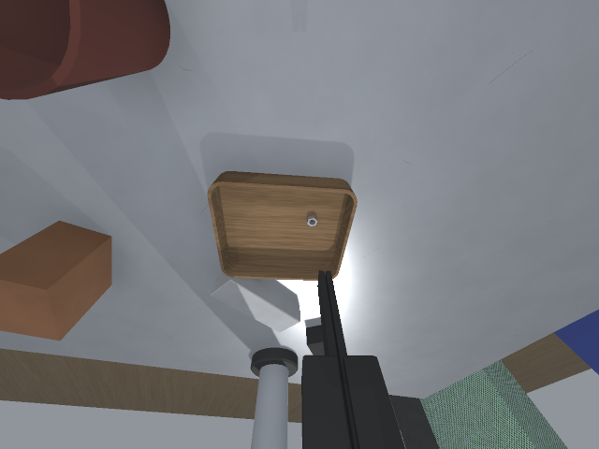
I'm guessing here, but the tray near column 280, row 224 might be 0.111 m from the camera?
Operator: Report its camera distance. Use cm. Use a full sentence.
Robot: The z-distance from the camera to the tray near column 280, row 224 is 22.1 cm.
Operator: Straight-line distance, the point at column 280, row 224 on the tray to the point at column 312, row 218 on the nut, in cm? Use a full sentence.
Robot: The vector from the point at column 280, row 224 on the tray to the point at column 312, row 218 on the nut has a length of 3.6 cm.
